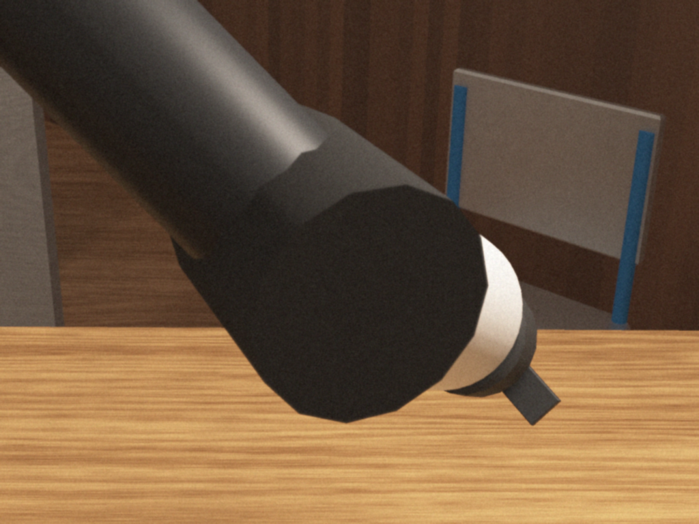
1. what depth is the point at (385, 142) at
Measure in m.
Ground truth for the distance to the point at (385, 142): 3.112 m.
3.112 m
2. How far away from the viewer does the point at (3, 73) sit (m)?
1.801 m
